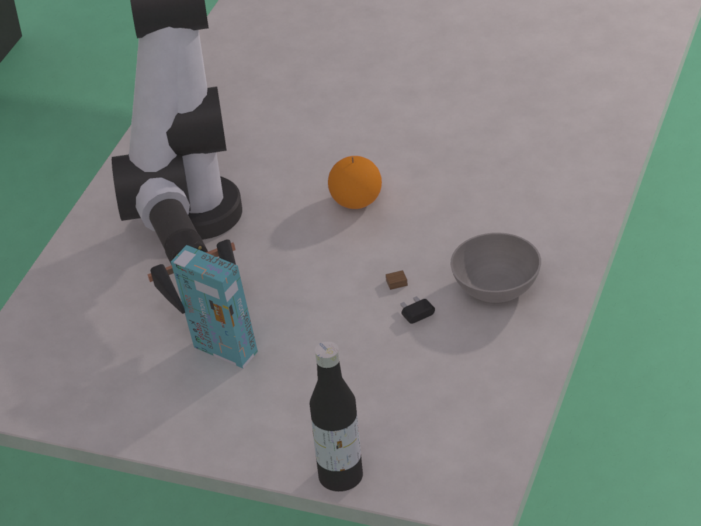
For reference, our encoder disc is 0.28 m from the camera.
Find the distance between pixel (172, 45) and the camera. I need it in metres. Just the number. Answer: 2.7
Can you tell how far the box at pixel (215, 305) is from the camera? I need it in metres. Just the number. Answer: 2.57
